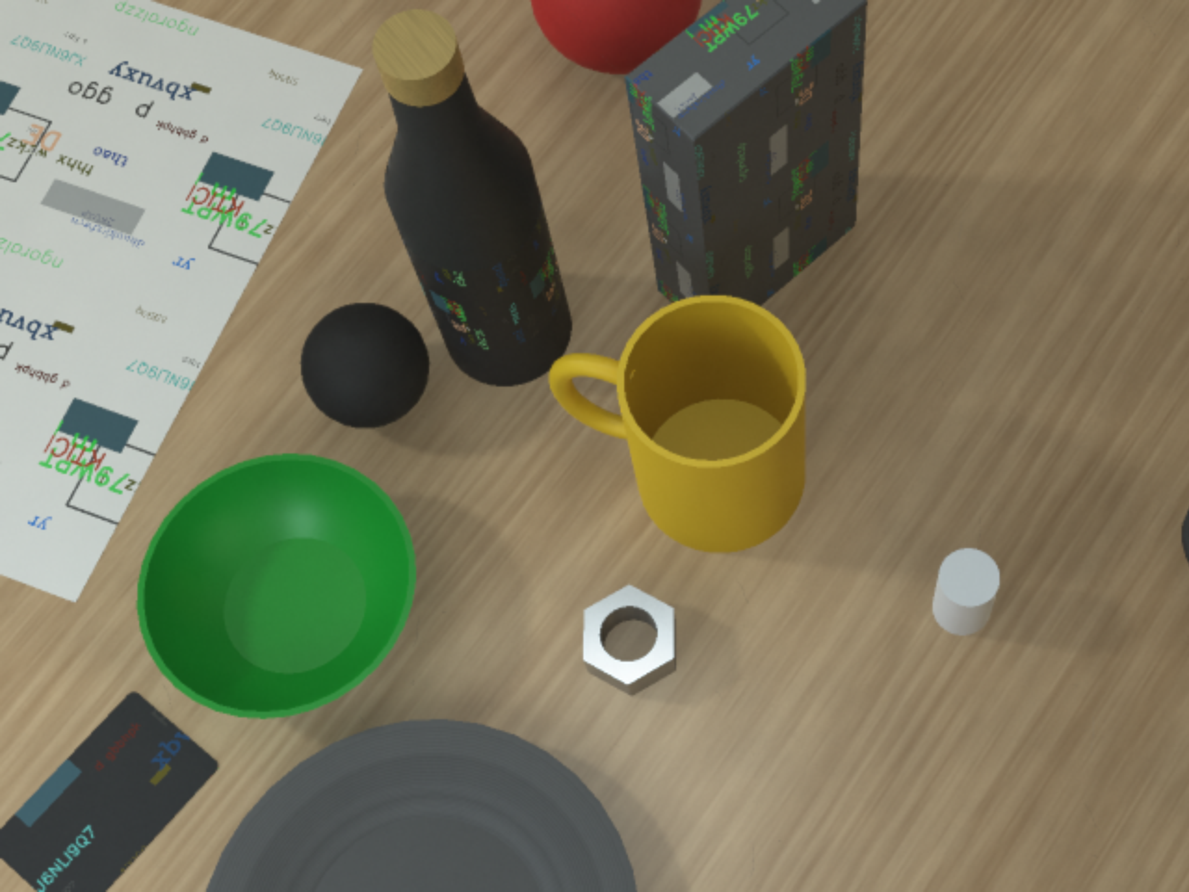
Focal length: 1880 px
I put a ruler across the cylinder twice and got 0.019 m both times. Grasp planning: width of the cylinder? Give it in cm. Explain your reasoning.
Real size ≈ 1.9 cm (given)
Answer: 1.9 cm
